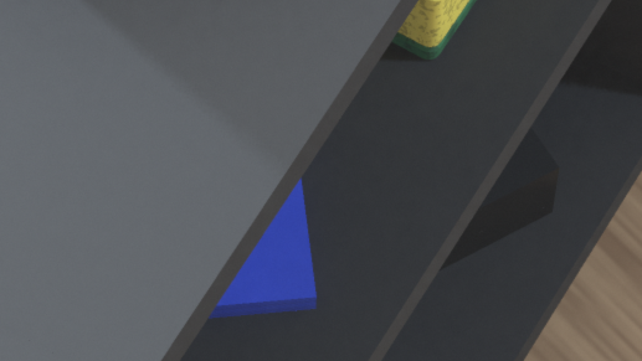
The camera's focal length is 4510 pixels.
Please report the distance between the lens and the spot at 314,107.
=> 1023 millimetres
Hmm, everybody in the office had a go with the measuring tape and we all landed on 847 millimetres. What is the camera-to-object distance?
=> 847 millimetres
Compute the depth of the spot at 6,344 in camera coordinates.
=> 821 millimetres
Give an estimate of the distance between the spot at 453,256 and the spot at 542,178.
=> 32 millimetres
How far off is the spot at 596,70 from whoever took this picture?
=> 1212 millimetres
